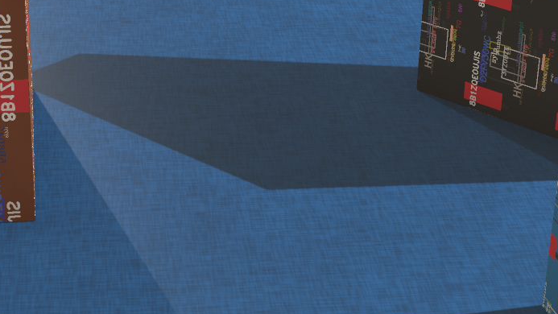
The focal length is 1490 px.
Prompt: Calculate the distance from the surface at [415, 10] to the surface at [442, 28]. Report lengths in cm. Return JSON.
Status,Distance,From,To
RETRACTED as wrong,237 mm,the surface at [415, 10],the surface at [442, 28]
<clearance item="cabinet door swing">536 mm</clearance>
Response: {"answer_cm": 17.9}

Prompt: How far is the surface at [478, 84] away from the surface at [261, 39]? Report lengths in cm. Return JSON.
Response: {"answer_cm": 19.4}

